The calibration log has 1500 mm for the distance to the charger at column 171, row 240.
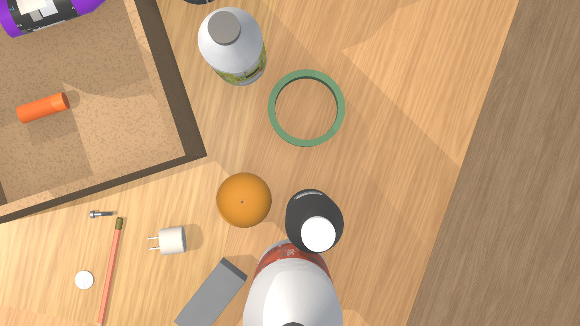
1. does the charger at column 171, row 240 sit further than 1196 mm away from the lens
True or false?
true
